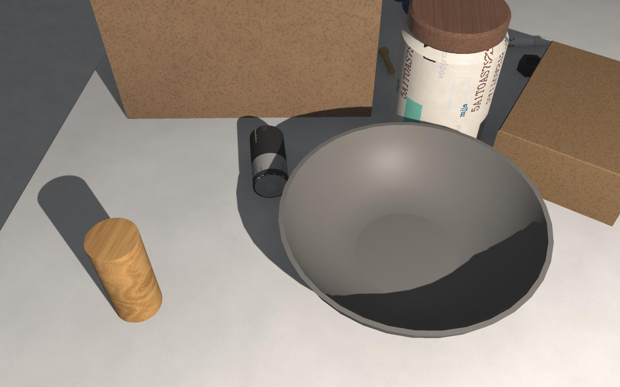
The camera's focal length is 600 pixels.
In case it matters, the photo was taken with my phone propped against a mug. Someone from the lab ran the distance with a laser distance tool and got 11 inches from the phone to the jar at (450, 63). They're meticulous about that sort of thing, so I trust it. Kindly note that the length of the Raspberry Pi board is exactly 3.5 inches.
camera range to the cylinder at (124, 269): 9.3 inches
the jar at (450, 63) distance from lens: 11 inches
